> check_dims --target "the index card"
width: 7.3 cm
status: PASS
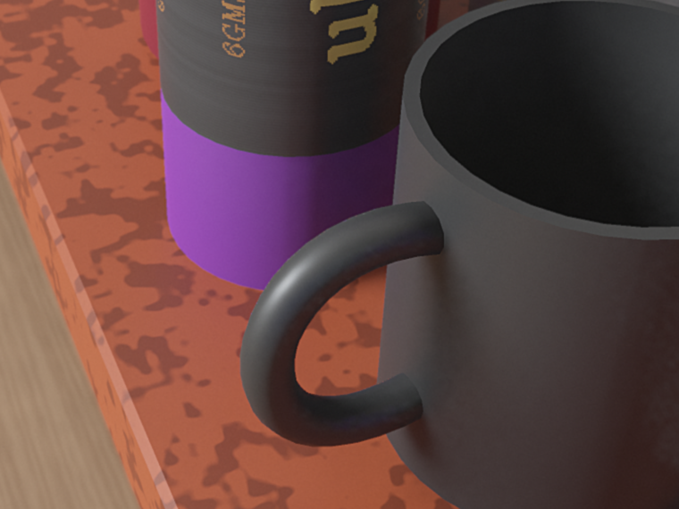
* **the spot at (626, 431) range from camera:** 25 cm
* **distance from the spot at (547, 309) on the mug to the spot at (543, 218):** 2 cm
